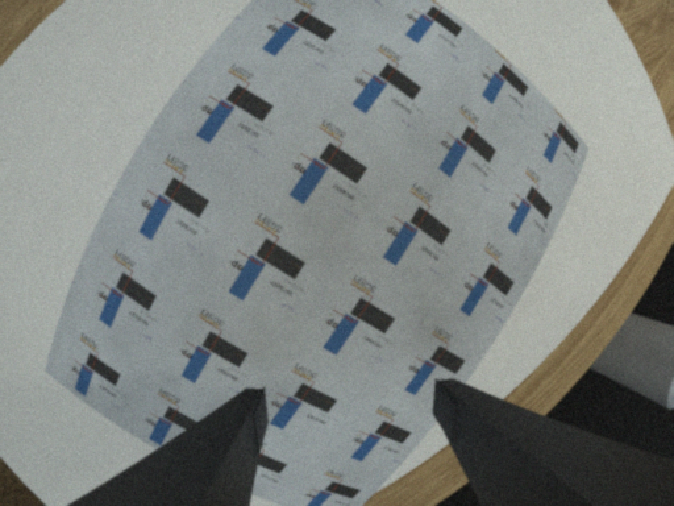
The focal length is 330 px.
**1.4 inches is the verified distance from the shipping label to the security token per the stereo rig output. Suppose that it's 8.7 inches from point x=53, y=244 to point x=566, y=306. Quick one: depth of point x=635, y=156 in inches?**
Roughly 5.2 inches

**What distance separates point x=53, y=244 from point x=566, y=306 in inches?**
8.7 inches

